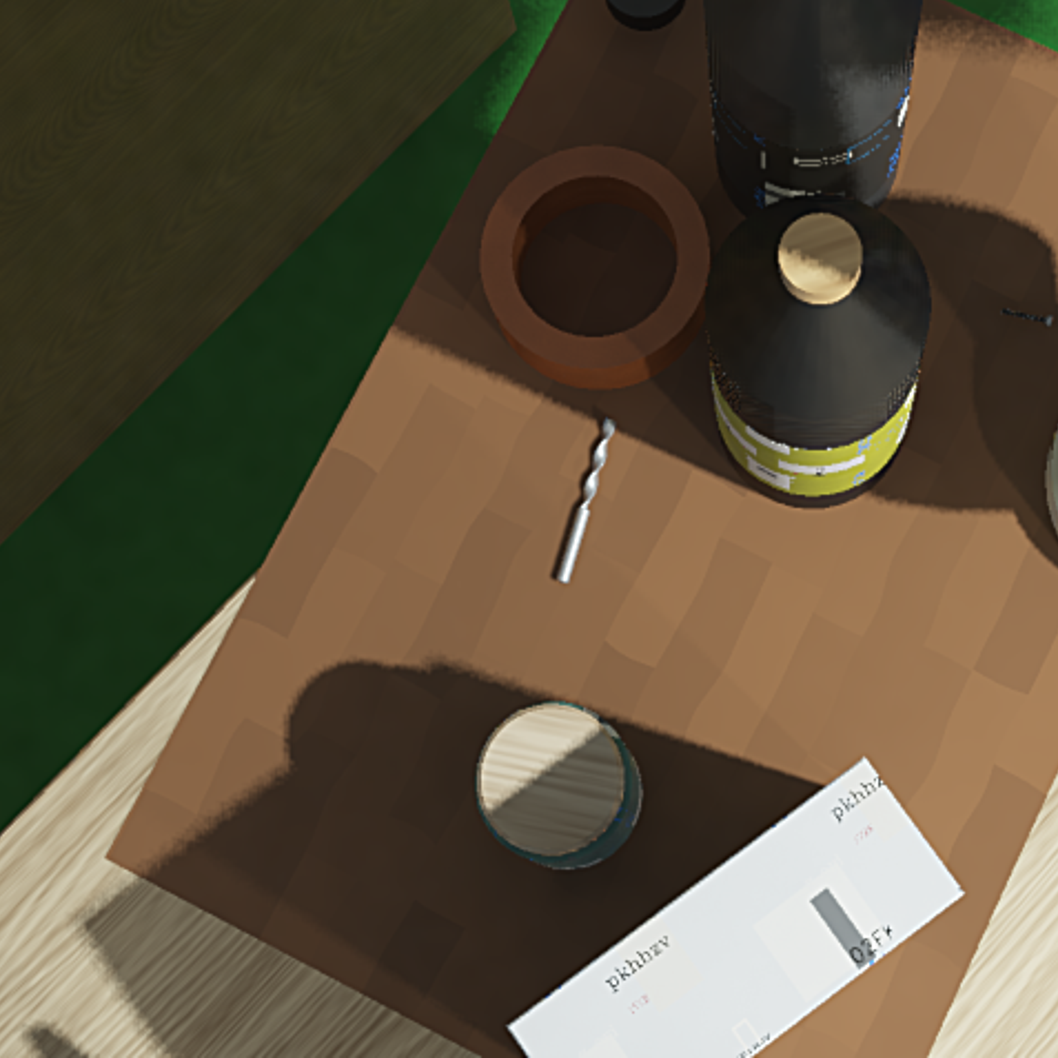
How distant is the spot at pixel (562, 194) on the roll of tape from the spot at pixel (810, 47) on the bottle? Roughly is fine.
Somewhere around 25 cm.

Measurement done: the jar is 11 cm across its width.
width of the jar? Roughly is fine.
From what you told me, 11 cm.

